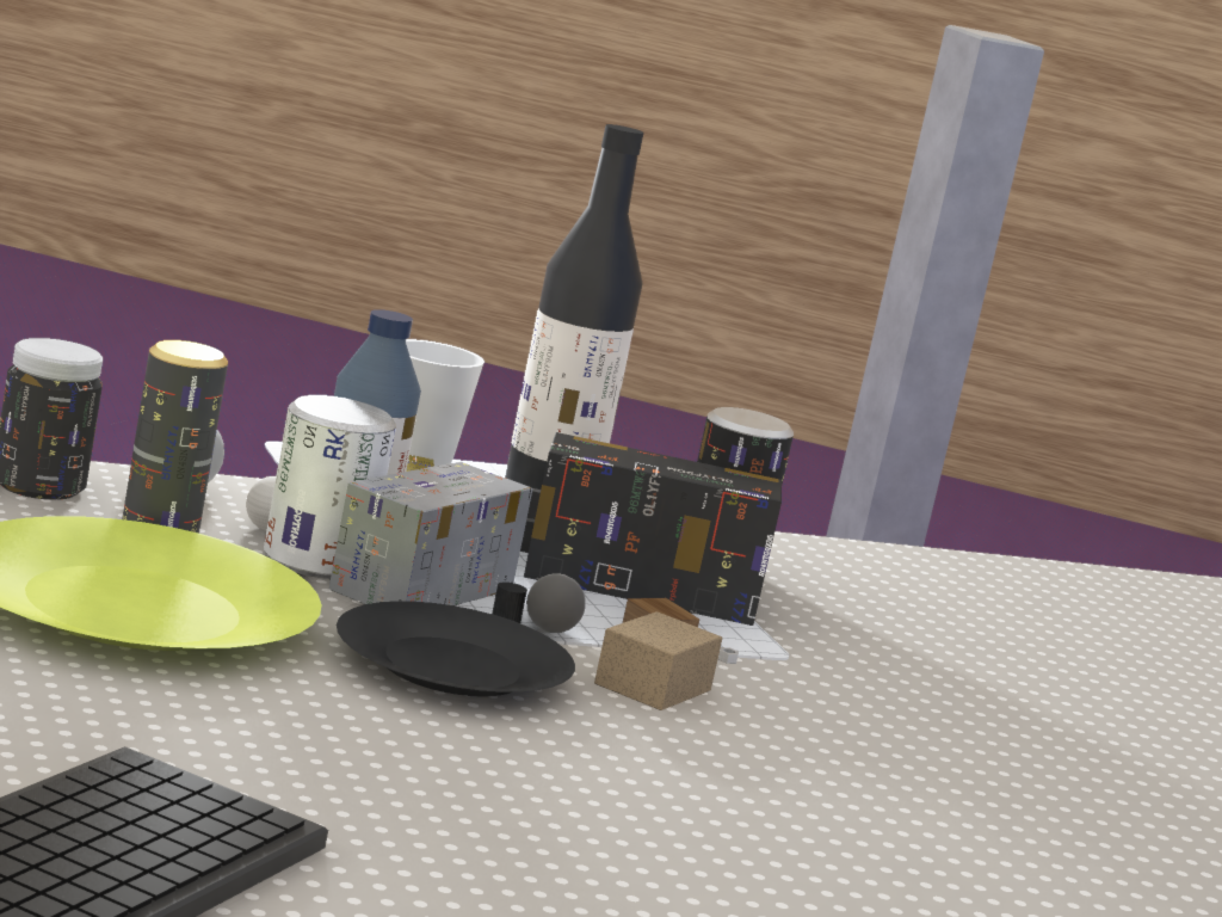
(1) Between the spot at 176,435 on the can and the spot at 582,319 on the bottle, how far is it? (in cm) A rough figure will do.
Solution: Approximately 38 centimetres
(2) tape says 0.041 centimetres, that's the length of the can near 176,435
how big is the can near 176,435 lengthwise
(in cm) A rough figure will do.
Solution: I think there's been a mix-up: it looks like 12 centimetres, not 0.041 centimetres.
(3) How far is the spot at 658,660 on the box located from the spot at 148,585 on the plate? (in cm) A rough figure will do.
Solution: Approximately 33 centimetres
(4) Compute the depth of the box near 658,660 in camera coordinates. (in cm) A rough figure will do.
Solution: Approximately 162 centimetres
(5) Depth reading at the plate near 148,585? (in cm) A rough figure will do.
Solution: Approximately 165 centimetres
